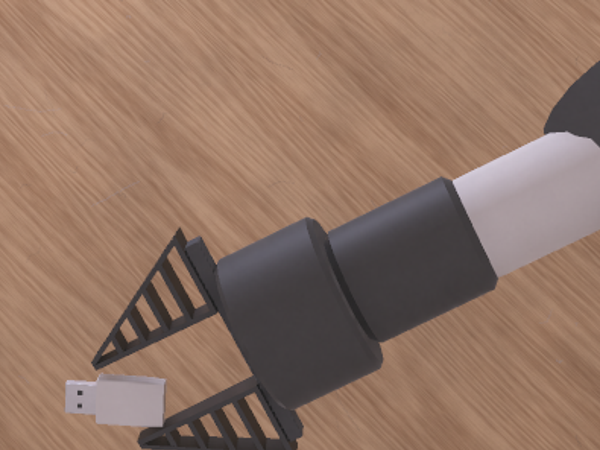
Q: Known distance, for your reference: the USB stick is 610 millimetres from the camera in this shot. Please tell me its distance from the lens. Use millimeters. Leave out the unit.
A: 610
